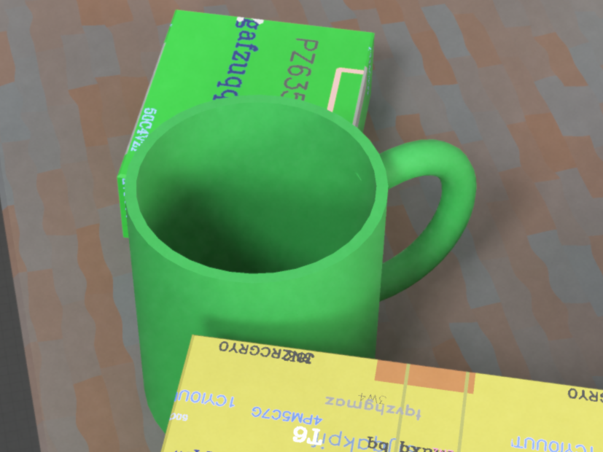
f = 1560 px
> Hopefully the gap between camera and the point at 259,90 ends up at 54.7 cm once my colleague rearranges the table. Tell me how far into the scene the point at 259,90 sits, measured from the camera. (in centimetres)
Approximately 50.2cm
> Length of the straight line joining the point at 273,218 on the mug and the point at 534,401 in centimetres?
Approximately 11.8cm
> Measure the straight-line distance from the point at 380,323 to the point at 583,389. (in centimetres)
Approximately 11.5cm
